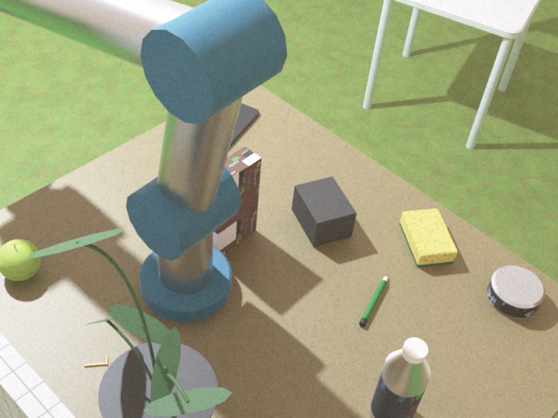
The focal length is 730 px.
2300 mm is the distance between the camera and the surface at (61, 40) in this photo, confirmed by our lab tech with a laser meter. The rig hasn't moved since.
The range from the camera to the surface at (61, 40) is 2300 mm.
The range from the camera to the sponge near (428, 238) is 1039 mm.
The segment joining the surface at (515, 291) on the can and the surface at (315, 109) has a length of 1262 mm.
